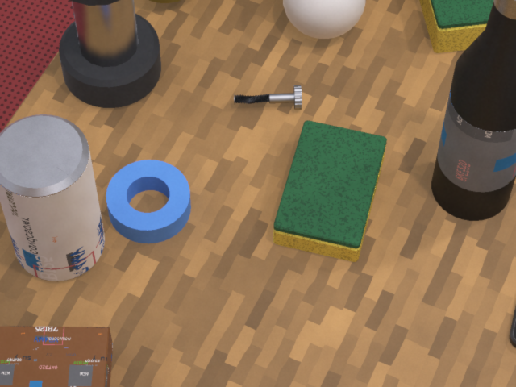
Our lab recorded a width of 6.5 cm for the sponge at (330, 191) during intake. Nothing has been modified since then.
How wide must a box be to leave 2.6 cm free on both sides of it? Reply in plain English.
That comes to 11.7 cm.
